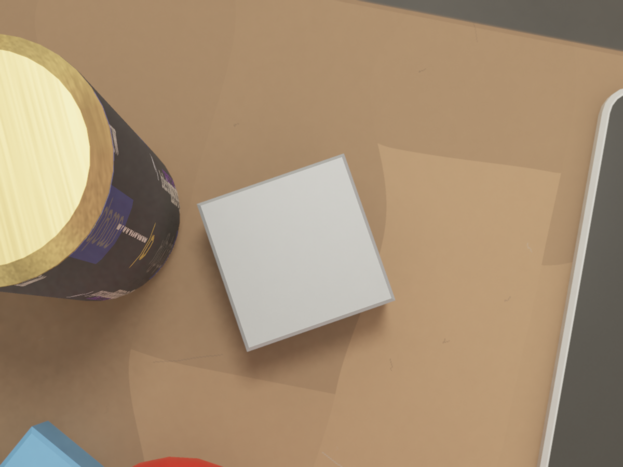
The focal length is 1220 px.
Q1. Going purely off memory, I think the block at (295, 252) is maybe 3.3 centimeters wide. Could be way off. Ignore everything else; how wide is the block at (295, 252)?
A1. About 4.3 centimeters.

